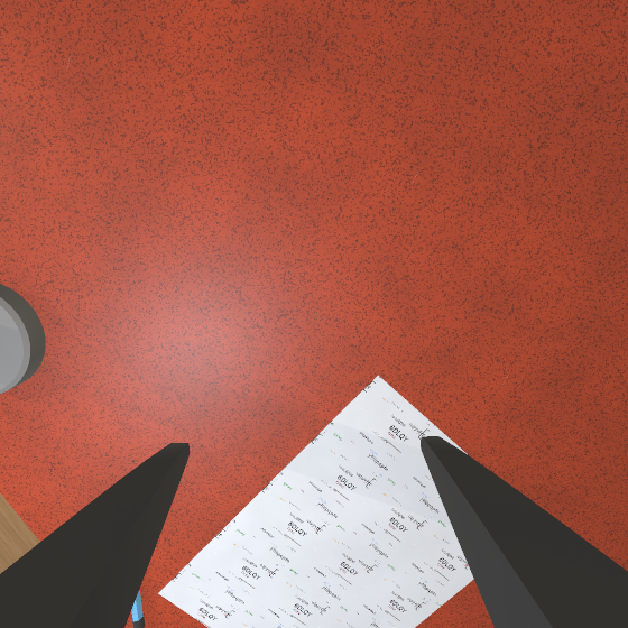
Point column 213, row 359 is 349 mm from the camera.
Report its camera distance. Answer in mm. 349 mm
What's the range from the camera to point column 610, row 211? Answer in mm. 321 mm
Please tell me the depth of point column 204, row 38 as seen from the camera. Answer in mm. 292 mm
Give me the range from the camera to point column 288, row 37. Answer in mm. 292 mm
